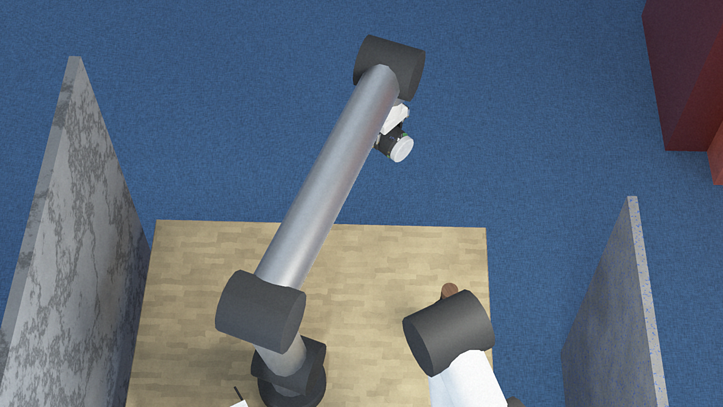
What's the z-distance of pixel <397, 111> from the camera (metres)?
1.88 m
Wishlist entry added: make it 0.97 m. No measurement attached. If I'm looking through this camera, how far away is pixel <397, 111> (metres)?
1.88 m
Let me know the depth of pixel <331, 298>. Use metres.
1.97 m
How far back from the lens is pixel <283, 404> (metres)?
1.81 m
